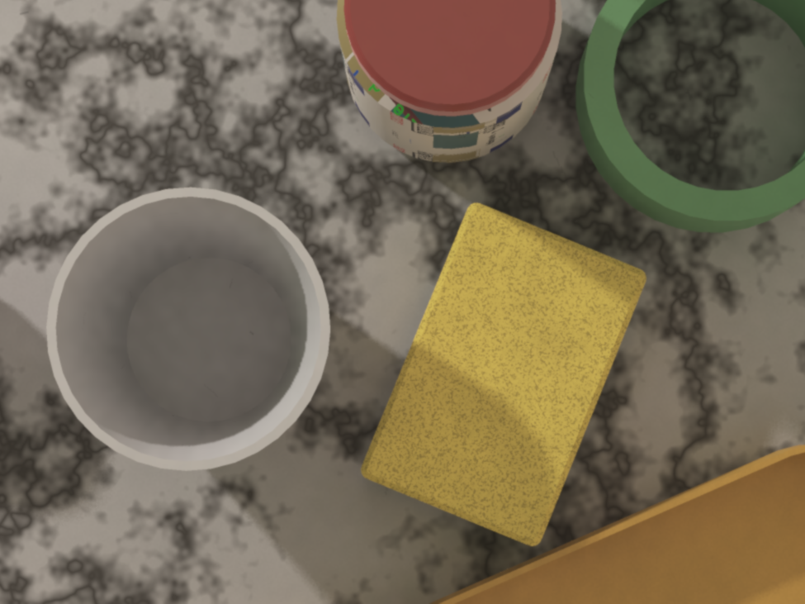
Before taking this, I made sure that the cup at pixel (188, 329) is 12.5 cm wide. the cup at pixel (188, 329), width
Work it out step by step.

True span = 12.5 cm (given)
There's nothing to calculate: the width is 12.5 cm.
